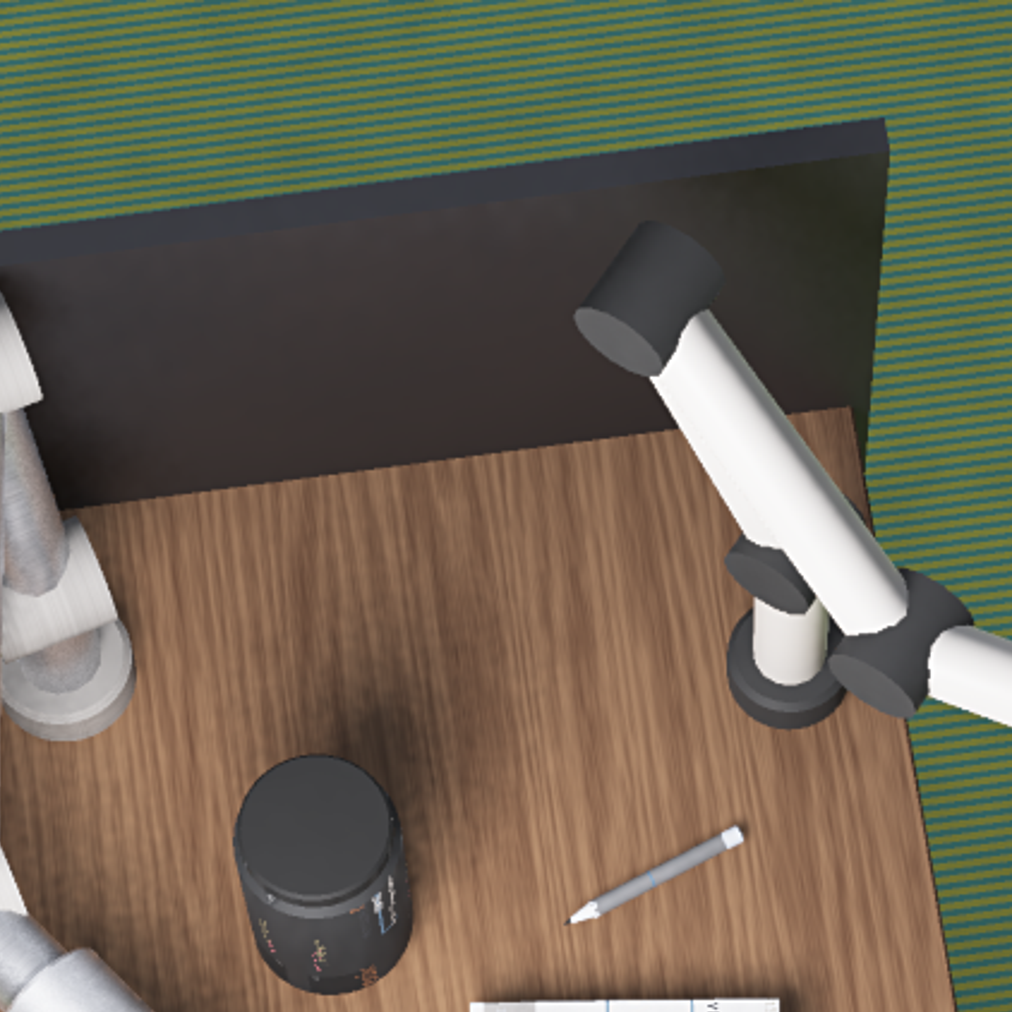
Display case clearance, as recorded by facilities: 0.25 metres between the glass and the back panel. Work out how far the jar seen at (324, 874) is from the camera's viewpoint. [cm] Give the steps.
Physical span: about 8.6 cm
Edges: (242, 888), (403, 861)
Span in the image = sqrt((403 - 242)^2 + (888 - 861)^2) = 163 px
Focal length: about 5130 px
Distance = focal length * physical span / span in the image = 5130 * 8.6 / 163 = 270.7 cm
